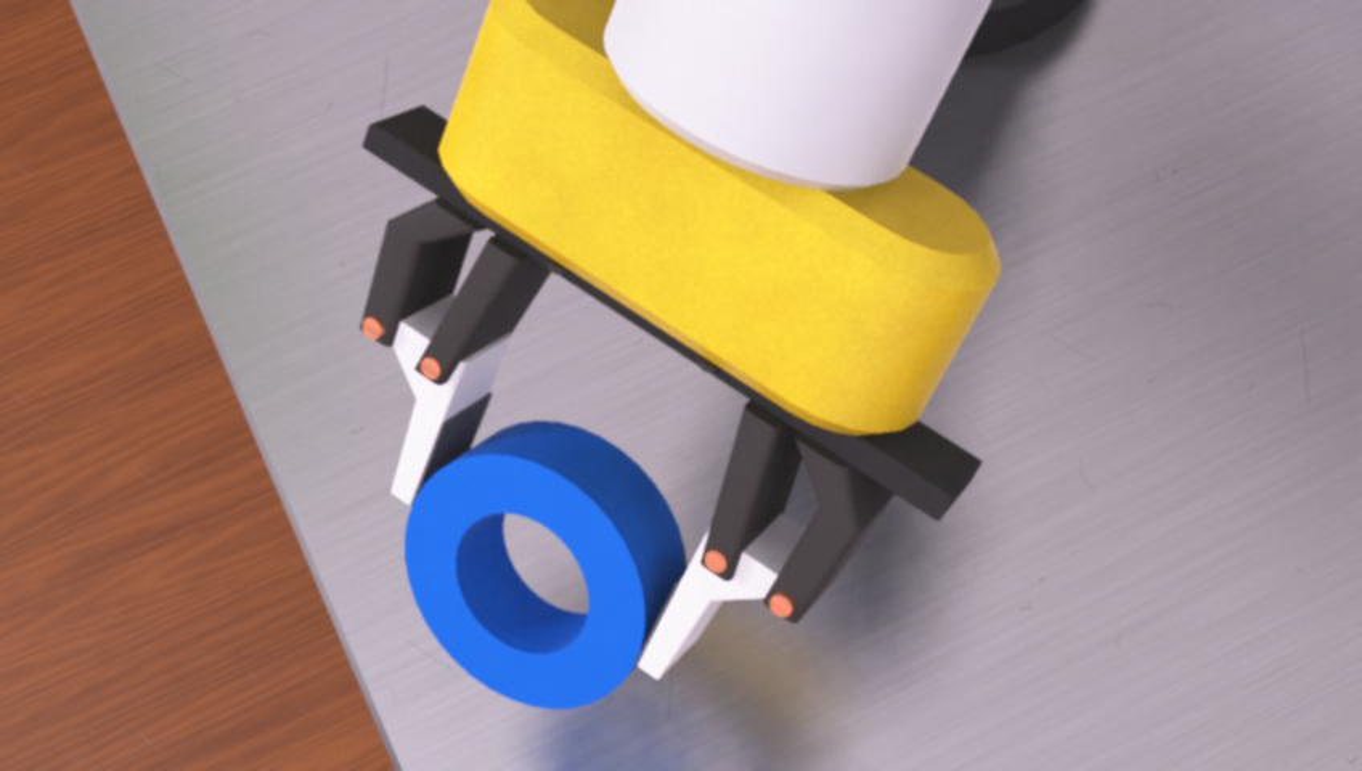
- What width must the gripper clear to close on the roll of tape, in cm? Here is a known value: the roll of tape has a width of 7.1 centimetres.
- 7.1 centimetres
